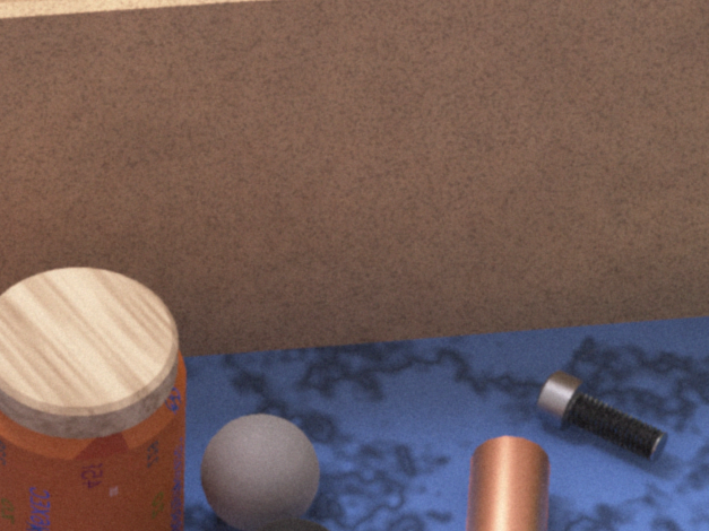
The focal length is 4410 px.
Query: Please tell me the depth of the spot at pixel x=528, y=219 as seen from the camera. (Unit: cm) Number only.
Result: 151
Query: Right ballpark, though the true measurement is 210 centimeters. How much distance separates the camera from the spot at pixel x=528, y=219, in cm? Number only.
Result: 210
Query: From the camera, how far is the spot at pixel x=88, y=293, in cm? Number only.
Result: 197
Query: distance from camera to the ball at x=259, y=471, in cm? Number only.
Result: 203
